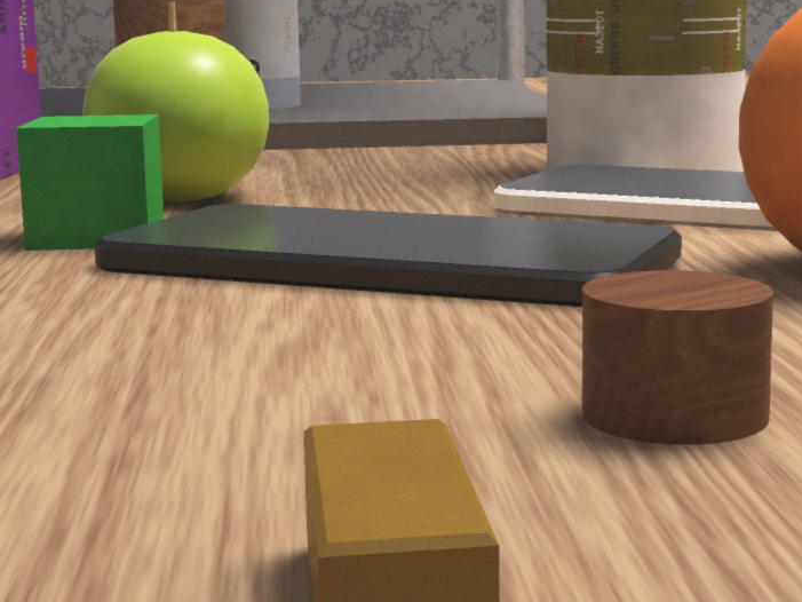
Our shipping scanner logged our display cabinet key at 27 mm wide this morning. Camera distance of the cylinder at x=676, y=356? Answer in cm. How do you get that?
True span ≈ 3.1 cm
Edge pixels: (582, 357), (770, 357)
Span in the image = 770 - 582 = 188 px
Focal length ≈ 1430 px
Distance from the camera = focal length × true span / span in the image = 1430 × 3.1 / 188 = 23.6 cm
